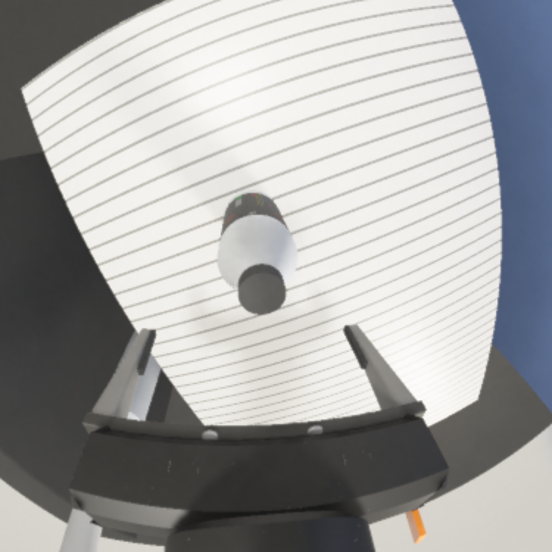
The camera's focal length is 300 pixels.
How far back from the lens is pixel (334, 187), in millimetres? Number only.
331
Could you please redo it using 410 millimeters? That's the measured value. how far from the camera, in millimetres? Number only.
410
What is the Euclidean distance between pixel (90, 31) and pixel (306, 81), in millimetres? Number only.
1138
